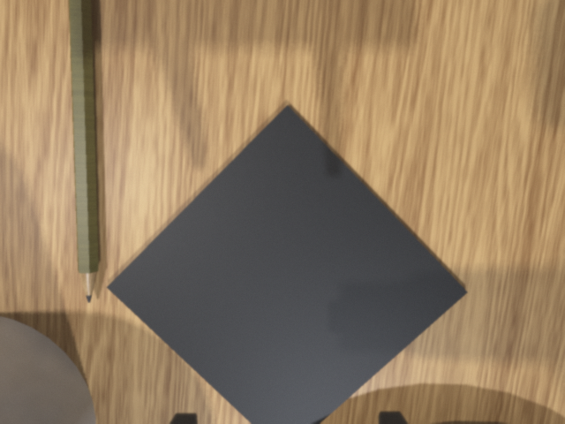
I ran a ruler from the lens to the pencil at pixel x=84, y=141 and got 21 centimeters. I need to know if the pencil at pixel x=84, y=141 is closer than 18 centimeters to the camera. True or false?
false
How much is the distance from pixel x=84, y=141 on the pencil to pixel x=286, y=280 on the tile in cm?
It comes to 11 centimeters.
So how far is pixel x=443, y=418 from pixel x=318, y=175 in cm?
I get 14 centimeters.
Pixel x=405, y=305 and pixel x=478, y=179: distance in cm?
I get 7 centimeters.
